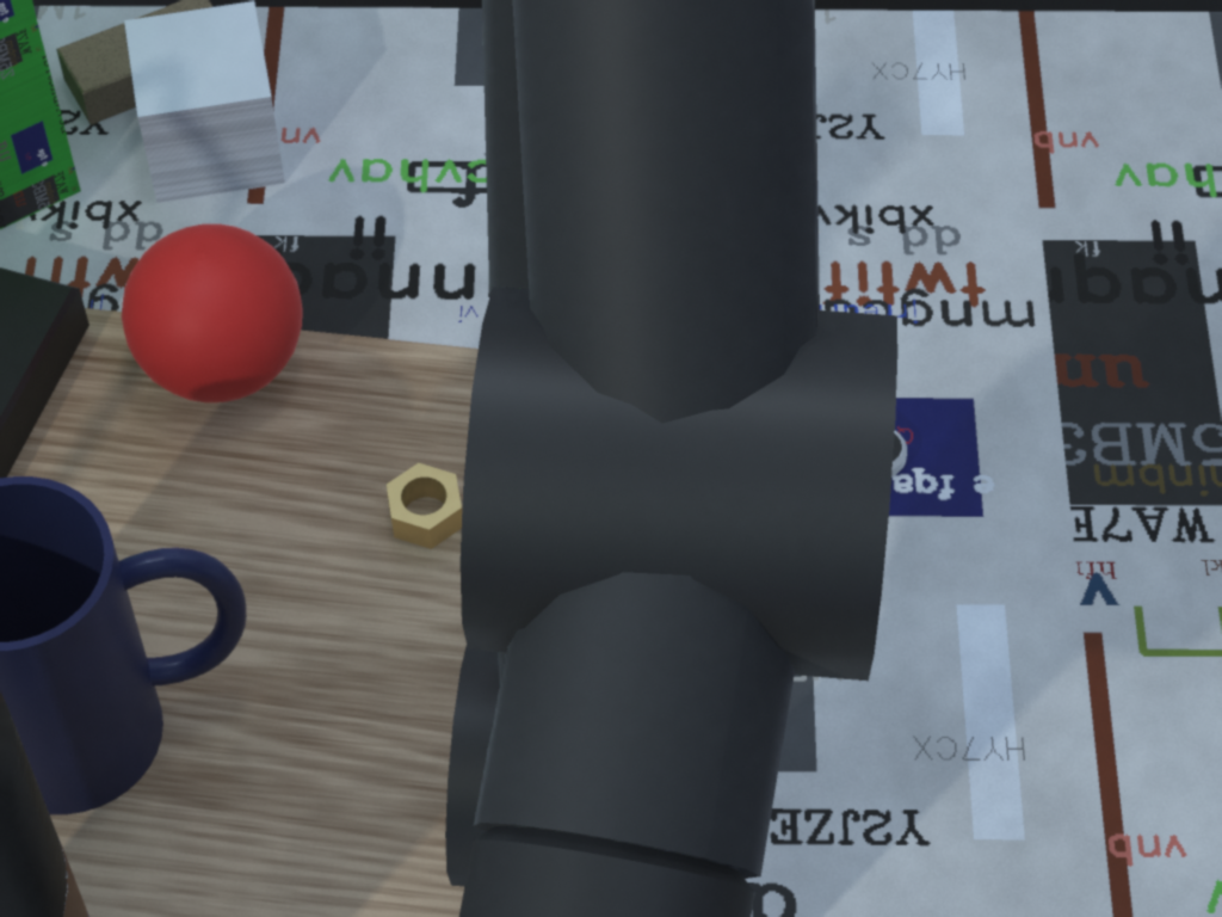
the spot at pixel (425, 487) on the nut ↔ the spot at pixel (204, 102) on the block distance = 179 mm
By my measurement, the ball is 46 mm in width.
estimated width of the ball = 46 mm
